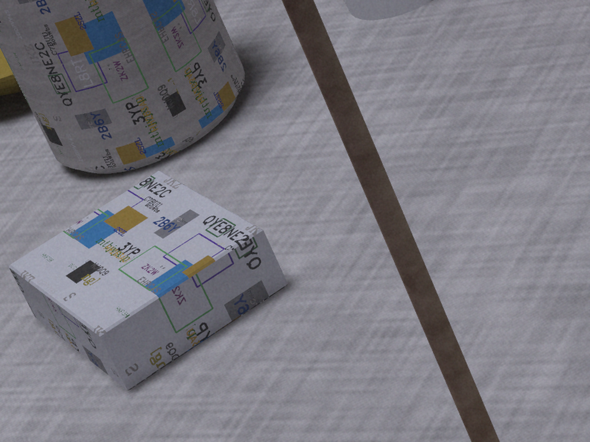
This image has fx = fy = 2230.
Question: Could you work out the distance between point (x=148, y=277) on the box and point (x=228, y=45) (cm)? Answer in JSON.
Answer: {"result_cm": 16.9}

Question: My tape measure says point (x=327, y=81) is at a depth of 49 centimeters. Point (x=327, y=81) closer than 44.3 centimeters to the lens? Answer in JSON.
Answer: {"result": false}

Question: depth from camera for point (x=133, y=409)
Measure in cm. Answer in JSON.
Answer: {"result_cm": 71.8}

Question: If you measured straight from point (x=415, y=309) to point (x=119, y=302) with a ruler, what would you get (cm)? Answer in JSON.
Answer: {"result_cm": 22.6}

